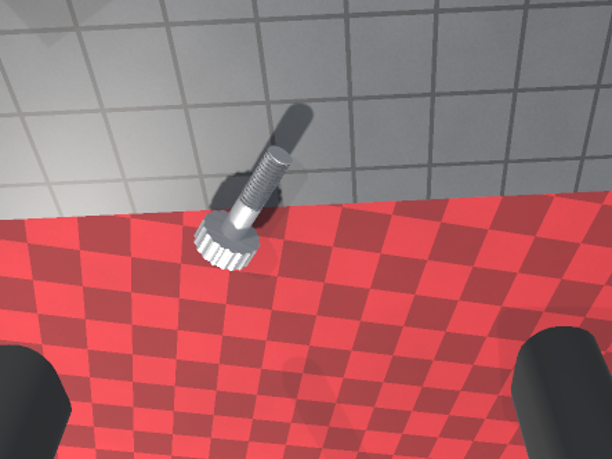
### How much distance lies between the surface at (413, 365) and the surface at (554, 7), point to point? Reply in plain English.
roughly 14.4 cm

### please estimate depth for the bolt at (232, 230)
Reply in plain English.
Depth: 20.1 cm.

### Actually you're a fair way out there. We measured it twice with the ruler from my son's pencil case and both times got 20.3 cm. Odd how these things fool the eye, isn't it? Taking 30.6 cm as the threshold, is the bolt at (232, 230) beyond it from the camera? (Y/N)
N

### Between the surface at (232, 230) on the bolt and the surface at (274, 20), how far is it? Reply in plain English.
I get 6.3 cm.

